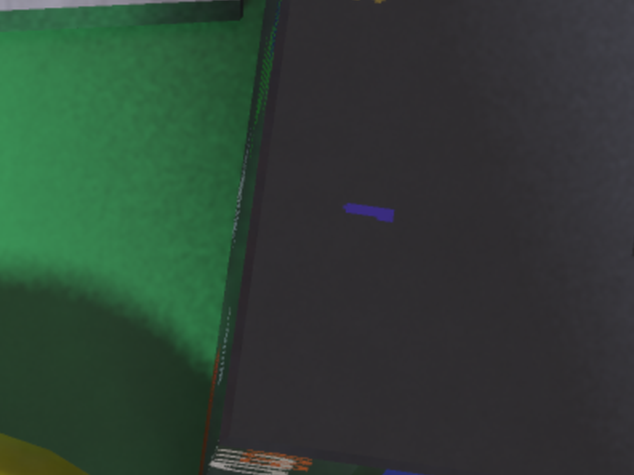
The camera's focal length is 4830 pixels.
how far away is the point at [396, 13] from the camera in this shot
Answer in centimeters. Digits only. 41.6
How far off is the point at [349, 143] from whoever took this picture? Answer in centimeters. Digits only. 41.4
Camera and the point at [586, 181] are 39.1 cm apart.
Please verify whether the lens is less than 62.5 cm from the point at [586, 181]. Yes
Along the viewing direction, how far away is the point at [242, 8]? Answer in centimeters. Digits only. 45.1
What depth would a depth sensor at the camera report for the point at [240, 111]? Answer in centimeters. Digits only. 45.3
